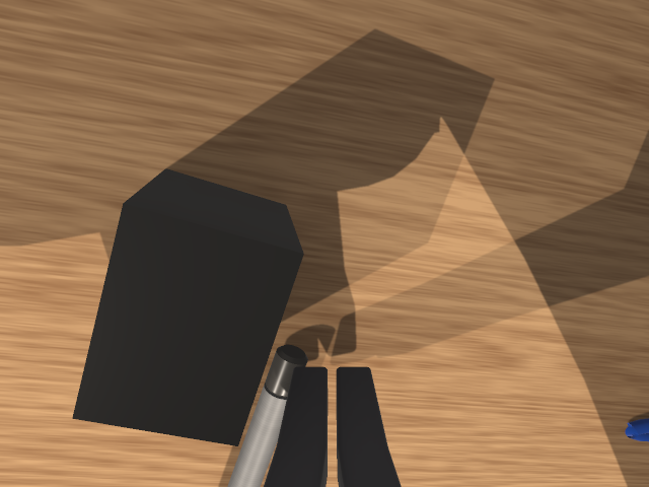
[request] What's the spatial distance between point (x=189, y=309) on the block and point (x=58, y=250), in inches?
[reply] It comes to 2in.
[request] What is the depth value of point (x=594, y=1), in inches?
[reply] Its depth is about 4.2in.
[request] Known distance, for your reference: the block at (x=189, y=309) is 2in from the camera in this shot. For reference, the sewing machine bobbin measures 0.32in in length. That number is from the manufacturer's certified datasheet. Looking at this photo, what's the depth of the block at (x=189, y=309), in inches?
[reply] Using the given value, 2in.
